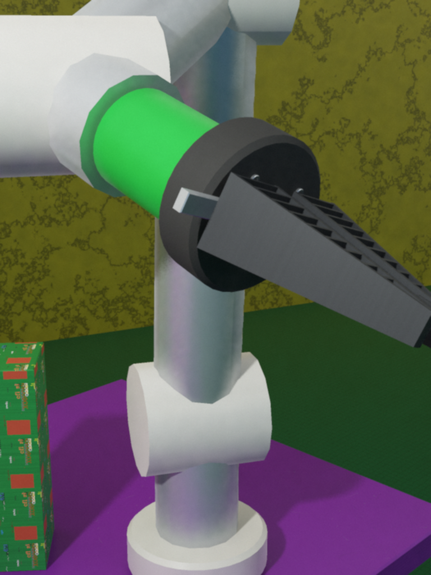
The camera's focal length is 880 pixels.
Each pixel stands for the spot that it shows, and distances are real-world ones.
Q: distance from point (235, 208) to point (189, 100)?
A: 0.252 meters
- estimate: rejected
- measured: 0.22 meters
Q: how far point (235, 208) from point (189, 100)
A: 0.22 meters
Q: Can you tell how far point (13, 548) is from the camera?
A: 0.674 meters
